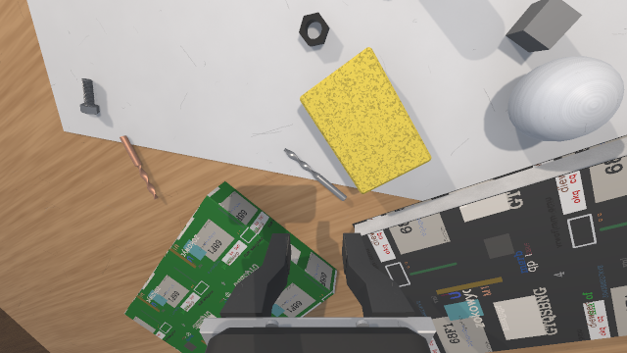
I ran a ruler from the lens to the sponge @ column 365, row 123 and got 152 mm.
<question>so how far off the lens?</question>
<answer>152 mm</answer>
